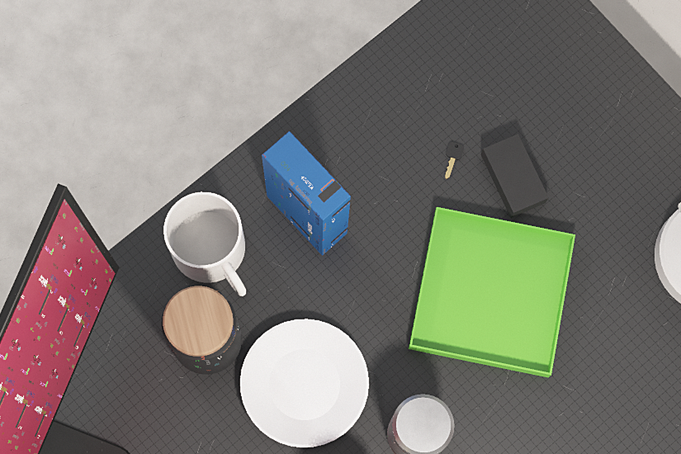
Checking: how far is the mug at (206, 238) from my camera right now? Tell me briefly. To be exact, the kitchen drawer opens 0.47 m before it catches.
Roughly 1.74 m.
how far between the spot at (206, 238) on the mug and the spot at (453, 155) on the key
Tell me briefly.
About 0.31 m apart.
